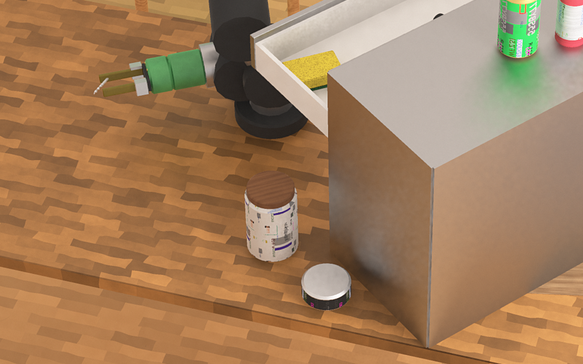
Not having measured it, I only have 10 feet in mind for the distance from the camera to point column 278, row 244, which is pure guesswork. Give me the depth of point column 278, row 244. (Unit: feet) 12.8 feet
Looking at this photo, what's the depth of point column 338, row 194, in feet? 12.5 feet
